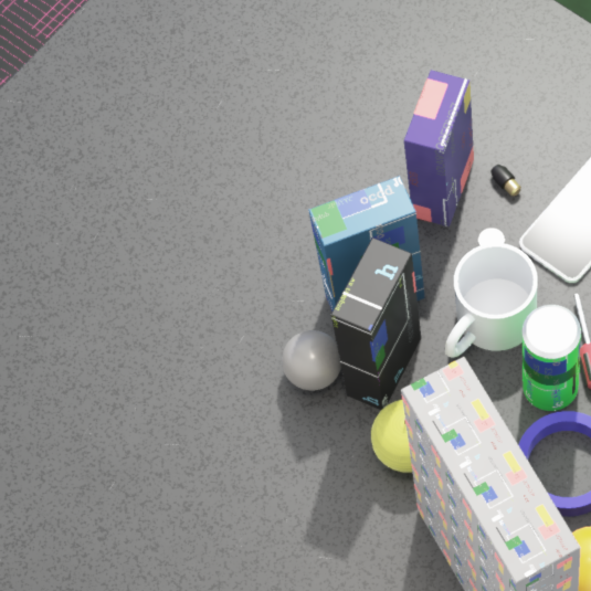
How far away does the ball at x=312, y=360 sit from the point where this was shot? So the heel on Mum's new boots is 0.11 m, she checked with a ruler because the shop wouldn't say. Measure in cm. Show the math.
Real size ≈ 5.2 cm
Endpoints: (283, 366), (339, 354)
Size in the image = √((339 - 283)² + (366 - 354)²) = 57 px
Focal length ≈ 2210 px
Depth = focal length · real size / size in the image = 2210 · 5.2 / 57 = 201.6 cm
